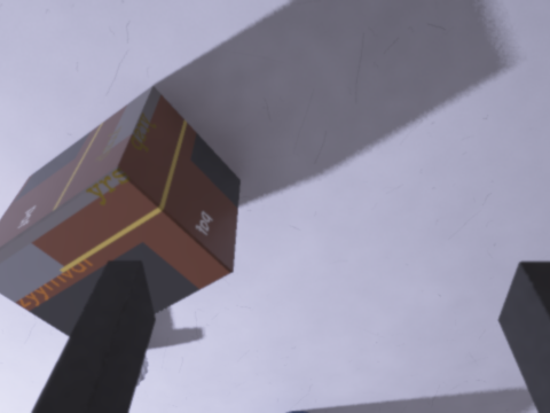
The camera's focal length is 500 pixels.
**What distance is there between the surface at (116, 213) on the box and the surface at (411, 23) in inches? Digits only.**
5.1

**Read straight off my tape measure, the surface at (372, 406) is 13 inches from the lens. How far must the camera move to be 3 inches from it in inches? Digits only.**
10

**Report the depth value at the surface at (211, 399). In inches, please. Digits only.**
12.6

